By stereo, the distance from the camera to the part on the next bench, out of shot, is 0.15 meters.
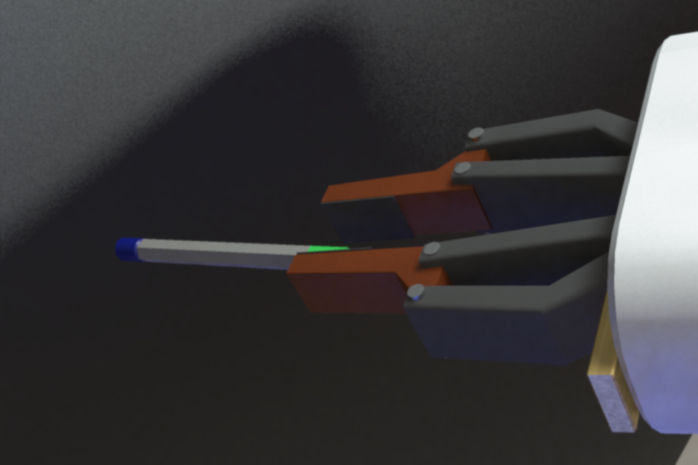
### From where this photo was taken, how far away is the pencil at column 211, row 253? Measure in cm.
34.8 cm.

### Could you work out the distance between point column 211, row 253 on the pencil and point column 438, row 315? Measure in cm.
9.7 cm.

